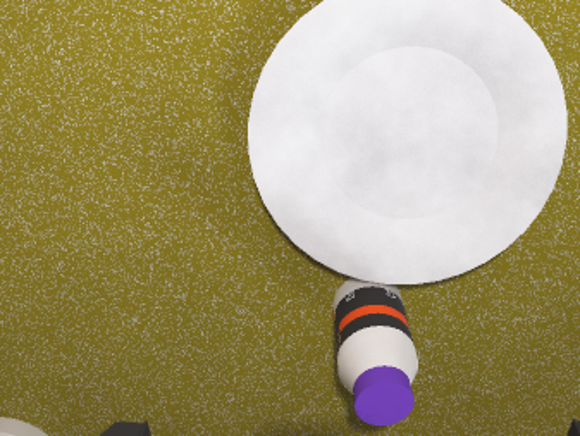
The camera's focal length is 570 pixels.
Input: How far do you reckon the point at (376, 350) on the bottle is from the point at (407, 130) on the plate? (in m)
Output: 0.12
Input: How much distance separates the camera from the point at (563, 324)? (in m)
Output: 0.362
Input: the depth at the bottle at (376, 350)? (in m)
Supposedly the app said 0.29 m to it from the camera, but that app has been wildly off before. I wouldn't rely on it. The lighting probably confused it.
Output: 0.285
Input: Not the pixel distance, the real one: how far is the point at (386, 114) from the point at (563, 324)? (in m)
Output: 0.198
